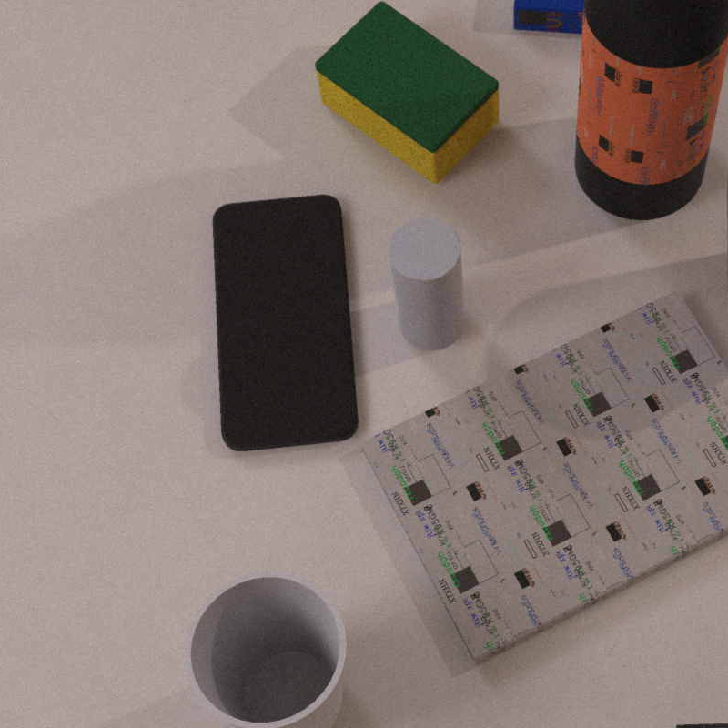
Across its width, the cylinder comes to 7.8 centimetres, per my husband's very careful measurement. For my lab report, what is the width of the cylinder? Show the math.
Physical size ≈ 7.8 cm, as given
Answer: 7.8 cm
